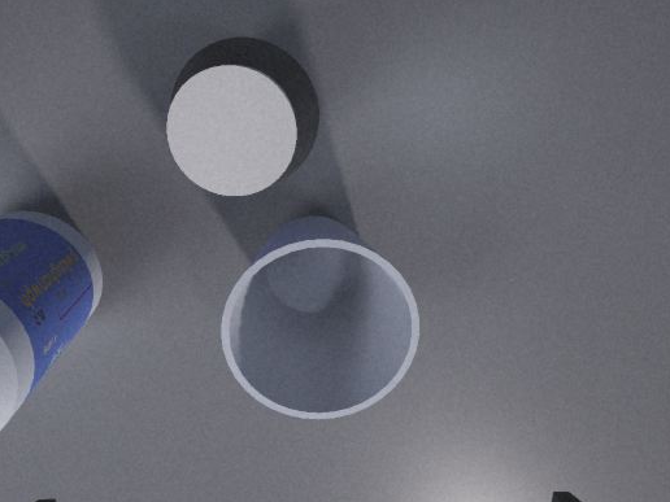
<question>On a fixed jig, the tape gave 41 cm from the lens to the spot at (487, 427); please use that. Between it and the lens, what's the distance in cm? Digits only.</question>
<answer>41</answer>
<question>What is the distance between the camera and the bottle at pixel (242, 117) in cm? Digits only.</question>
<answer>16.4</answer>
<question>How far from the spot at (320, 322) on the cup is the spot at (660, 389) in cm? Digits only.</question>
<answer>24.9</answer>
